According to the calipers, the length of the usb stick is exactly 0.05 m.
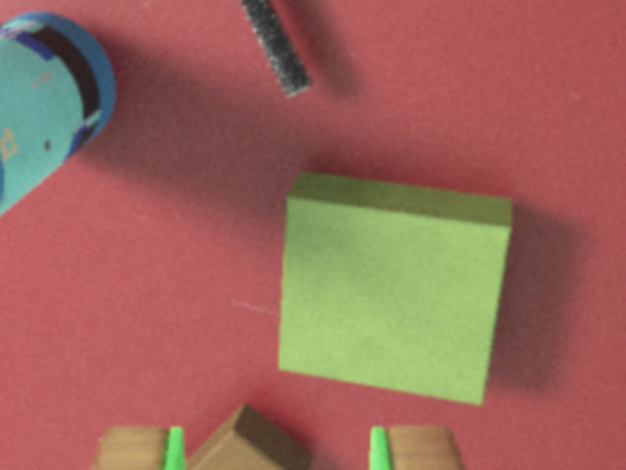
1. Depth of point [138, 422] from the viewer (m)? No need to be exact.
about 0.44 m
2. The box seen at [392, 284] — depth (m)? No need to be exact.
about 0.35 m
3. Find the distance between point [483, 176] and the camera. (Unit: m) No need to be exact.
about 0.35 m
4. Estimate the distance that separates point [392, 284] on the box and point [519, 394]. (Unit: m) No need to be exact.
about 0.08 m
